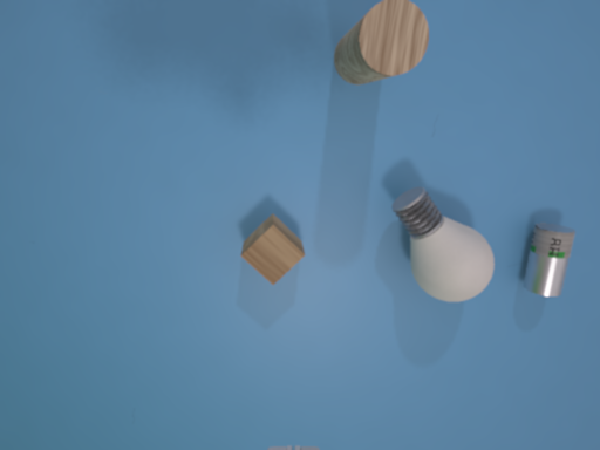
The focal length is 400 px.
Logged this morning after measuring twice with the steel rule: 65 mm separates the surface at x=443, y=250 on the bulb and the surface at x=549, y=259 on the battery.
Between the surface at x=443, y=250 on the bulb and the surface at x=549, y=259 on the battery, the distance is 65 mm.
